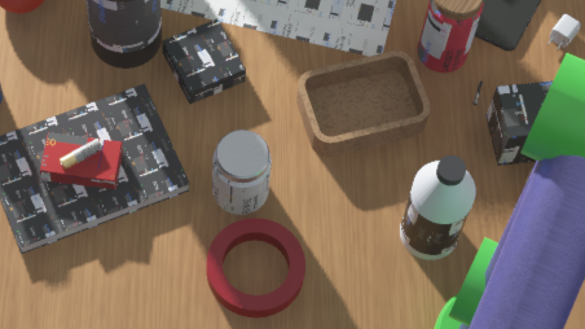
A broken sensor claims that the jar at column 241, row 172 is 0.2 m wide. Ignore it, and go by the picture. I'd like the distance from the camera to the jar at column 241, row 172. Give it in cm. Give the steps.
True span ≈ 6.4 cm
Opposite edges: (212, 172), (269, 172)
Span in the image = 269 - 212 = 57 px
Focal length ≈ 1500 px
Distance from the camera = focal length · true span / span in the image = 1500 · 6.4 / 57 = 168.4 cm
